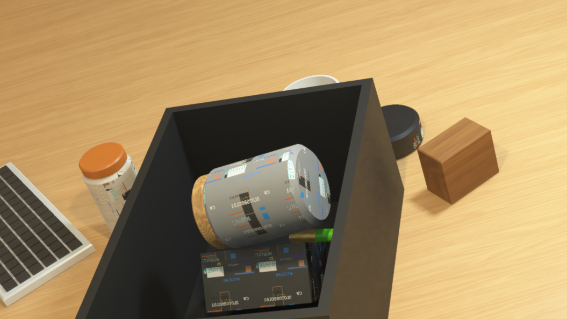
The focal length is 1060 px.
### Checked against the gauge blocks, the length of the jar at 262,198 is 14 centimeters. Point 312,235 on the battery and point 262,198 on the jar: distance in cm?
8 centimeters

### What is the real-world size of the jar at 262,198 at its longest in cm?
14 centimeters

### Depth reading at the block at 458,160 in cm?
123.6 centimeters

